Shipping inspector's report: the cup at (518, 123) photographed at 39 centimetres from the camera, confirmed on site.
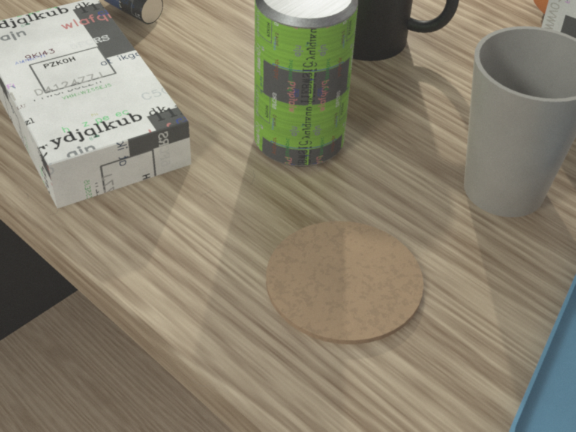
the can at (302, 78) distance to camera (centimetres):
41.6
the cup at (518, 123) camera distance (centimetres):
39
